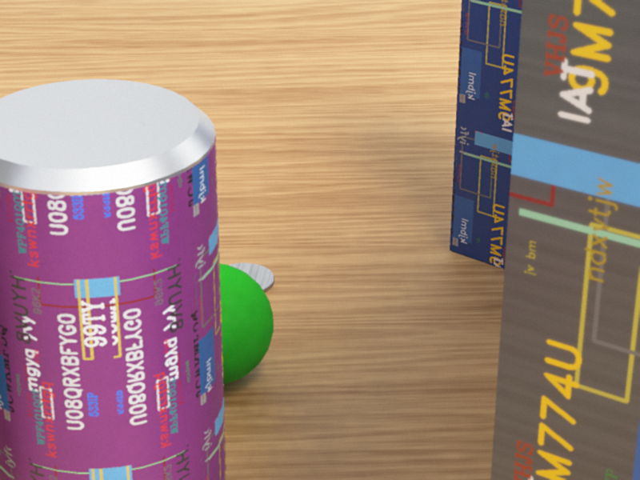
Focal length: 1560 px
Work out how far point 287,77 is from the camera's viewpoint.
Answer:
30 inches.
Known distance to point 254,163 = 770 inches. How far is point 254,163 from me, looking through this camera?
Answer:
That 770 inches doesn't fit this picture. I'd estimate 26 inches.
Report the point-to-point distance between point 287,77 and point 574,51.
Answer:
19 inches.
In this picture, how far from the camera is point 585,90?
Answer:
11 inches.
